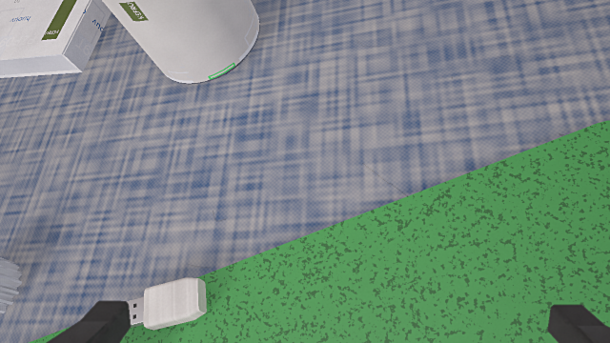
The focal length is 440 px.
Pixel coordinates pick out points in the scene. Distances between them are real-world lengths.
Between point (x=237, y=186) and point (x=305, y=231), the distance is 0.048 m.
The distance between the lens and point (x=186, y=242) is 0.232 m.
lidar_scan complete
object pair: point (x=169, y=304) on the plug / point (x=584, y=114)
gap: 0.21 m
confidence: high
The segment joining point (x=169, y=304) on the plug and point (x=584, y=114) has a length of 0.21 m.
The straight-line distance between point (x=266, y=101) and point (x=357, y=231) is 0.101 m.
